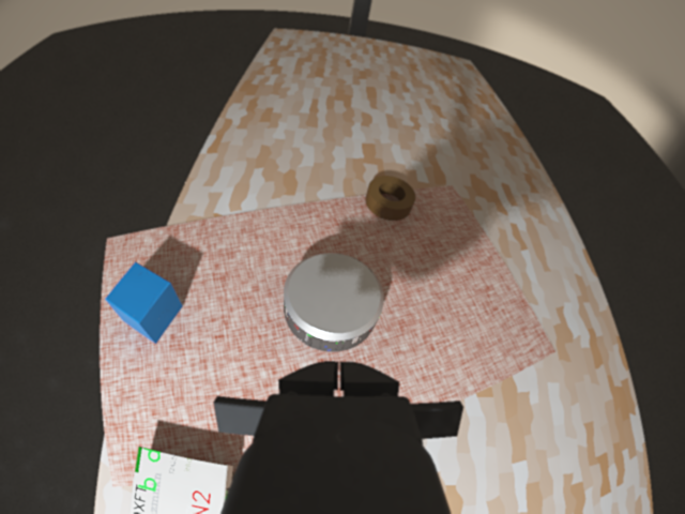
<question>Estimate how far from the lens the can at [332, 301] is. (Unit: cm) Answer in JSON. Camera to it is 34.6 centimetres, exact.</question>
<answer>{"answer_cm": 34.6}</answer>
